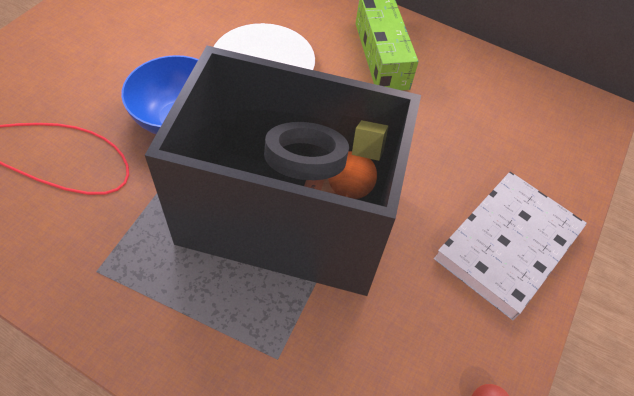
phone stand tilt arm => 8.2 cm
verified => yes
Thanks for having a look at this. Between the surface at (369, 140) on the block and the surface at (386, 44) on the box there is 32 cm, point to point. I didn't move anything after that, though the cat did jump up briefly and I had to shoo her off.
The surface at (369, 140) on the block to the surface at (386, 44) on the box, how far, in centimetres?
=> 32 cm
